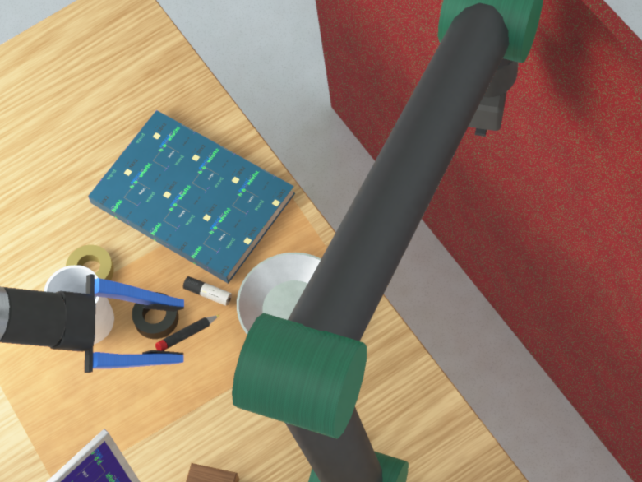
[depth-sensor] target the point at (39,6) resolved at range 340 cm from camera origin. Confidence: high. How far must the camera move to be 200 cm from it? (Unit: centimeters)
140 cm
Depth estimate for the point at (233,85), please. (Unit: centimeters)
About 328 cm
